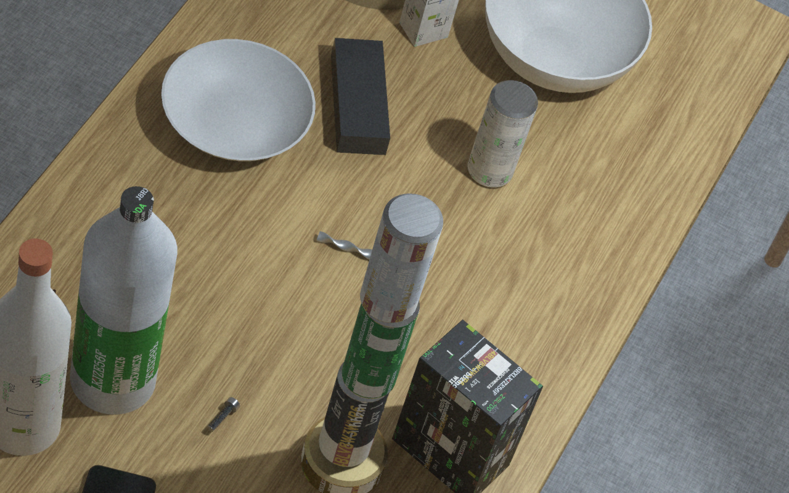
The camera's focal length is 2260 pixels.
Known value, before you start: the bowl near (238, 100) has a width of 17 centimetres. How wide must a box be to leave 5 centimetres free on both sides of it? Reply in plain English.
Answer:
That would be 27 centimetres.
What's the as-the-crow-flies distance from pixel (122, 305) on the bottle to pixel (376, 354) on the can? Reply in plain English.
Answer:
The 3D distance between pixel (122, 305) on the bottle and pixel (376, 354) on the can comes to 25 centimetres.
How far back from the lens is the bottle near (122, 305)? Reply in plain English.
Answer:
The depth at the bottle near (122, 305) is 212 centimetres.
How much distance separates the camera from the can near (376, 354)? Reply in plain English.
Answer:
Measured from the camera, the can near (376, 354) is 208 centimetres away.
